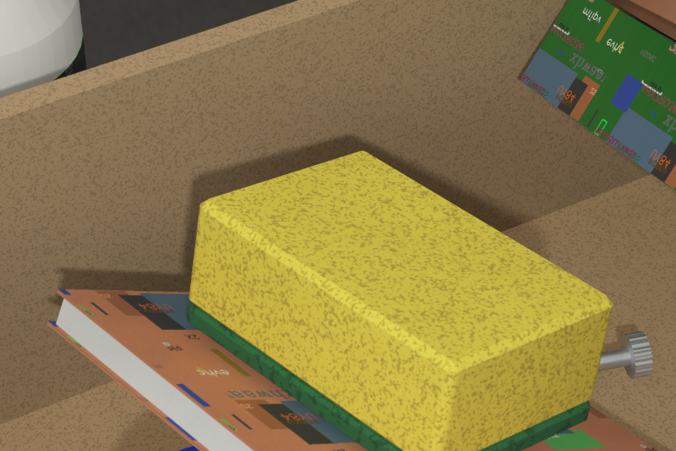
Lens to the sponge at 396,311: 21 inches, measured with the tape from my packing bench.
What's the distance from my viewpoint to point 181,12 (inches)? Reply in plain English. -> 32.1 inches from the camera.
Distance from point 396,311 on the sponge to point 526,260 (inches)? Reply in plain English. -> Straight line: 1.9 inches.
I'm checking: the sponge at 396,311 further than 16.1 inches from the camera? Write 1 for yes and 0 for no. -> 1
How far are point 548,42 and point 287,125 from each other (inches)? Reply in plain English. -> It comes to 3.4 inches.
